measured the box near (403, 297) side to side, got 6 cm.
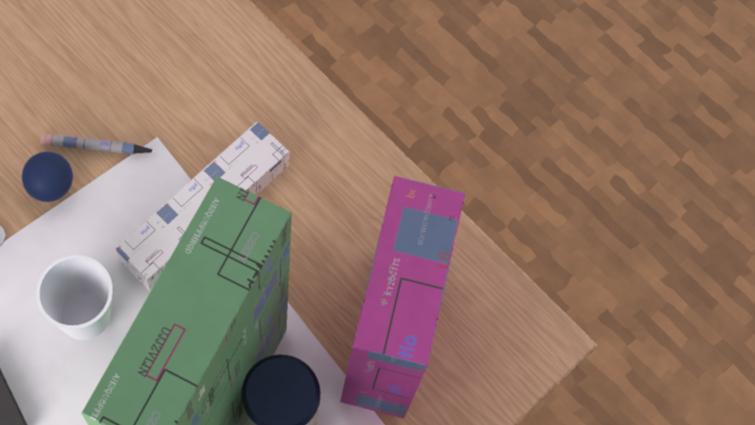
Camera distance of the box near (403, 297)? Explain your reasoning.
Physical size ≈ 6.0 cm (as stated)
Opposite edges: (366, 289), (439, 307)
Size in pixels = √((439 - 366)² + (307 - 289)²) = 75 px
Focal length ≈ 1360 px
Depth = focal length × physical size / size in pixels = 1360 × 6.0 / 75 = 108.8 cm
